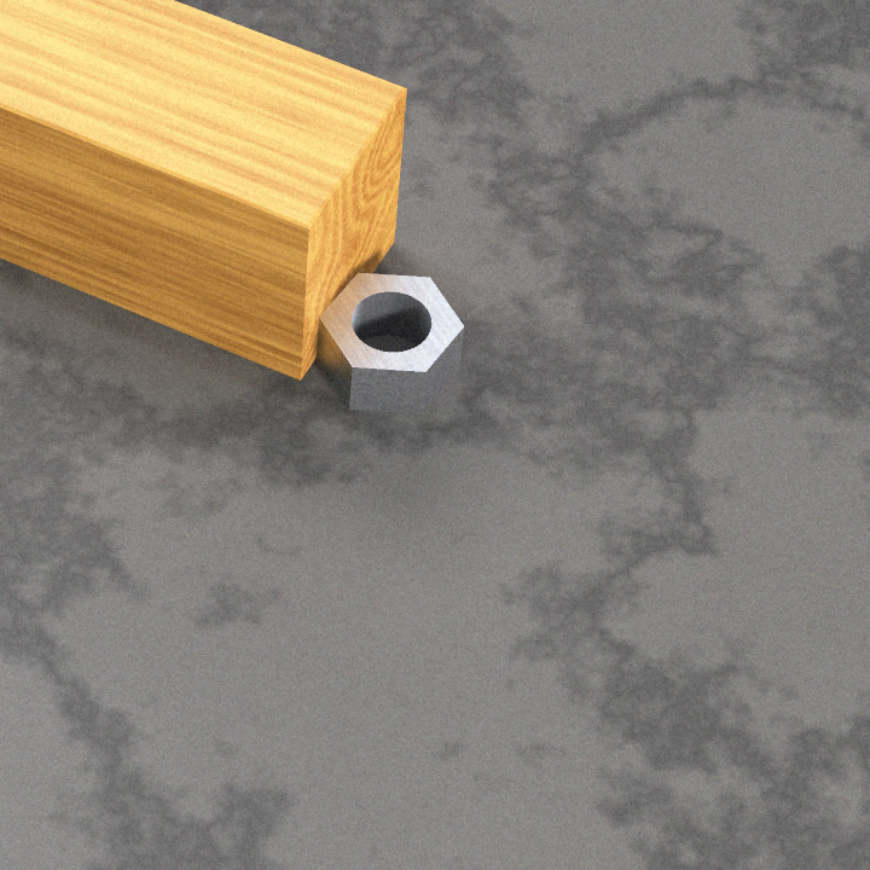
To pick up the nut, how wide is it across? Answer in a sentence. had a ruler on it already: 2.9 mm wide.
About 2.9 cm, going by the photo. Is 2.9 mm a typo?

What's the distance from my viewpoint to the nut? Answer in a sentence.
The camera is 77.2 cm from the nut.

